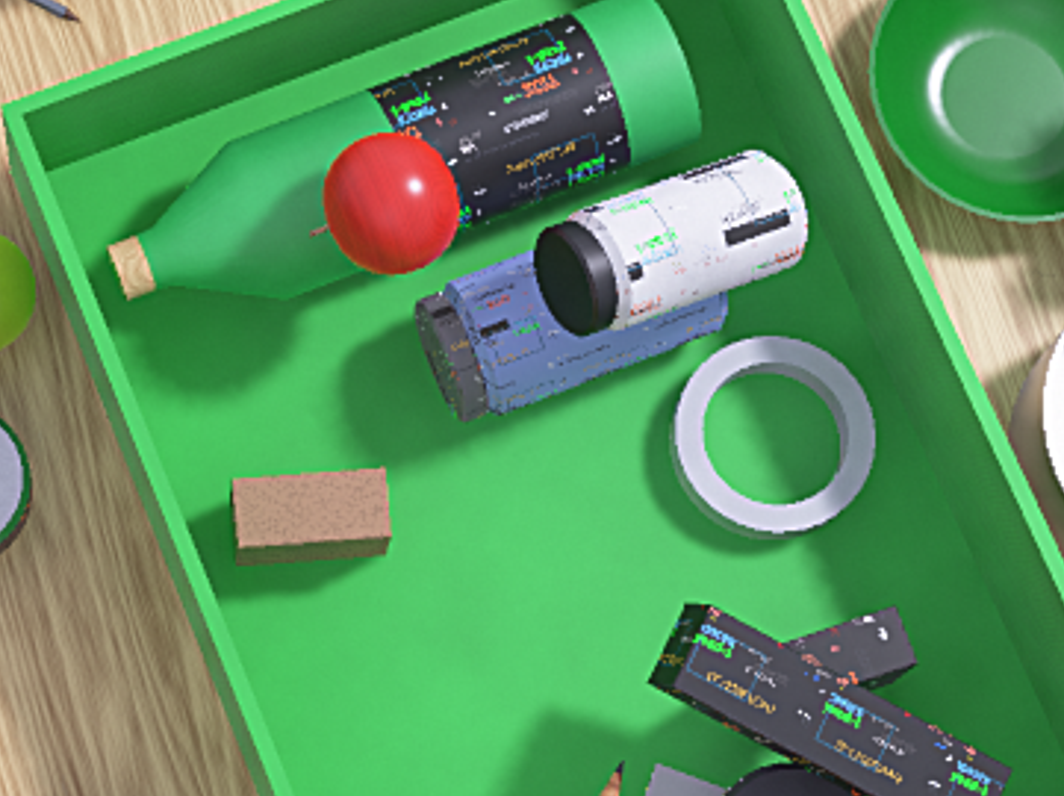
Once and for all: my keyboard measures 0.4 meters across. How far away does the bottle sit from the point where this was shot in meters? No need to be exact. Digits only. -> 1.9
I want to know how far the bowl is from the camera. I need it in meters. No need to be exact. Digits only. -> 2
